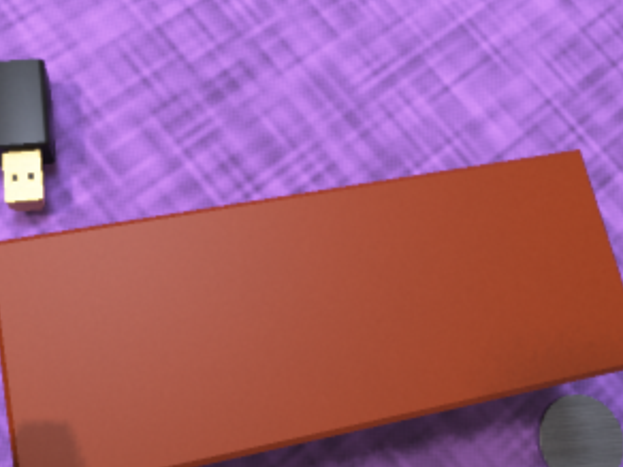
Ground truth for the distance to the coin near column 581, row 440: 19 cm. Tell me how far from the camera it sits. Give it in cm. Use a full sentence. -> The camera is 19 cm from the coin near column 581, row 440.
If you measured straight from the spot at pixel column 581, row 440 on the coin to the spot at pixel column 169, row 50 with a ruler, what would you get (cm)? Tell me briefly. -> Straight line: 14 cm.
